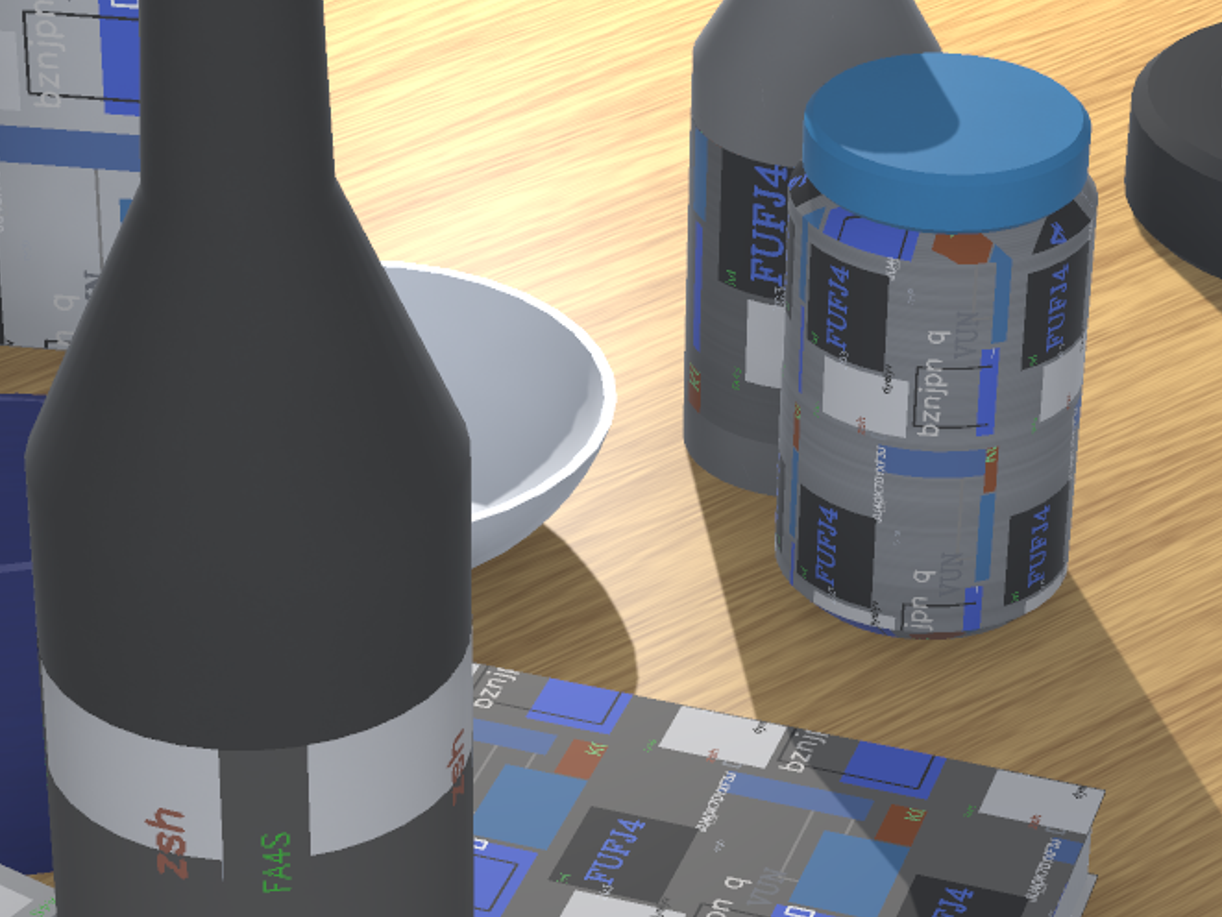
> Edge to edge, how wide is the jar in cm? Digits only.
6.9
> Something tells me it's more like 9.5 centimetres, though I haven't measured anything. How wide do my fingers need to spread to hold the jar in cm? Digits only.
6.9
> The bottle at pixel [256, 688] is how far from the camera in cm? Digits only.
71.9
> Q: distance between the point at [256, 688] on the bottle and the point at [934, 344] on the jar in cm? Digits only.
29.9
